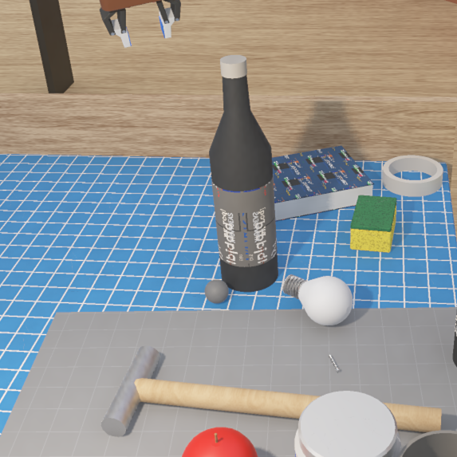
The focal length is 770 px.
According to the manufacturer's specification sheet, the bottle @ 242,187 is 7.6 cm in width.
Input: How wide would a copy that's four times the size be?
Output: 30.4 cm
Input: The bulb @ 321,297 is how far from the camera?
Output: 92.9 cm
